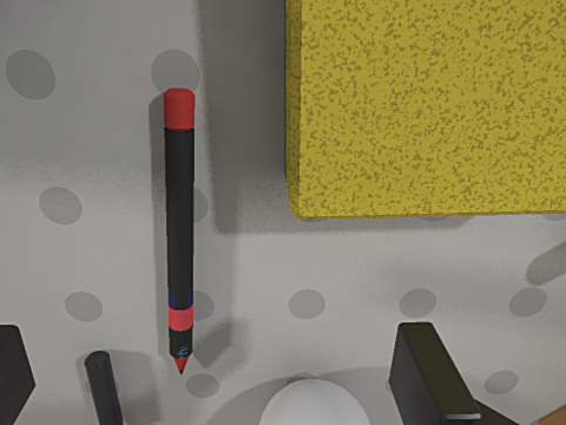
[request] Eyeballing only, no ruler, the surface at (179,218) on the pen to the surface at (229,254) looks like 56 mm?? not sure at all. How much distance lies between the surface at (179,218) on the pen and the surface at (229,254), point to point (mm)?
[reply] 23
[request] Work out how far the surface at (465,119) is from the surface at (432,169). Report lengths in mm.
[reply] 13
